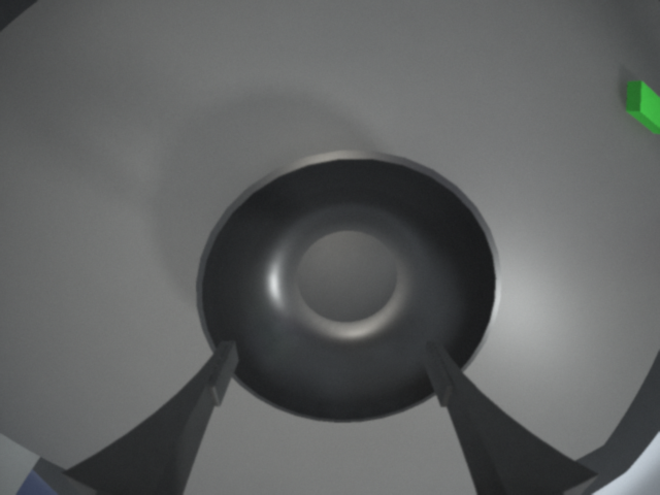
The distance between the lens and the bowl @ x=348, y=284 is 0.175 m.
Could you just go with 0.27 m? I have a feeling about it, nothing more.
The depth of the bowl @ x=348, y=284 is 0.175 m.
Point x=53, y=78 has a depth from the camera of 0.13 m.
